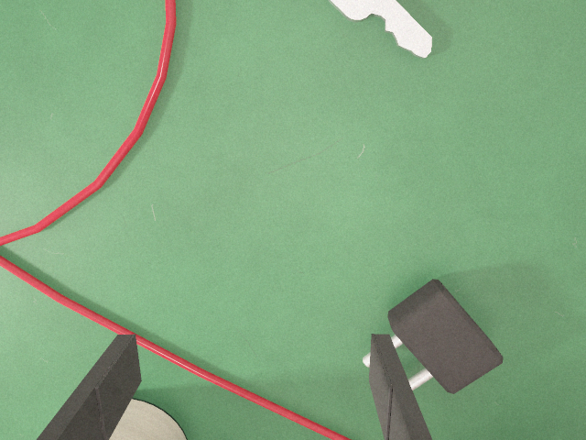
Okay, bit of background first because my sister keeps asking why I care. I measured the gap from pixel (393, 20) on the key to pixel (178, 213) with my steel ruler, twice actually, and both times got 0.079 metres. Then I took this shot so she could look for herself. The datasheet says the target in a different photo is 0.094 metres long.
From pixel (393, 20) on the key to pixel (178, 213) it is 0.079 metres.
